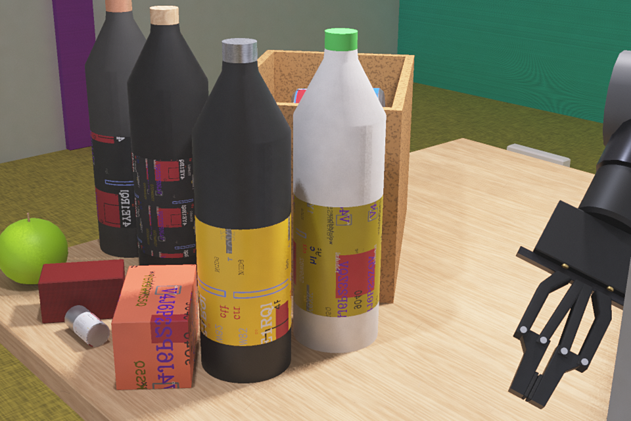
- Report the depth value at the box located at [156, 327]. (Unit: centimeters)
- 78.9 cm
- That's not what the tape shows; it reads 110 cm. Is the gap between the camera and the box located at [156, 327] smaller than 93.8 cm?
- no
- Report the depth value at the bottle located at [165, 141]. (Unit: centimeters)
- 131.4 cm
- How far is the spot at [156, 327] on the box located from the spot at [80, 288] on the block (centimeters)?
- 23.4 cm
